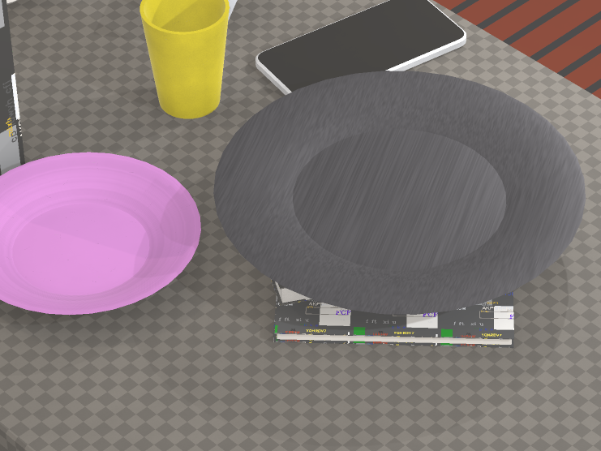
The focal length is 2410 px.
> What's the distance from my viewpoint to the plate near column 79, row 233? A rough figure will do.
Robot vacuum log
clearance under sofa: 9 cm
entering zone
176 cm.
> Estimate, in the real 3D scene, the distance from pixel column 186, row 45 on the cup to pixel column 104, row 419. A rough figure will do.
32 cm.
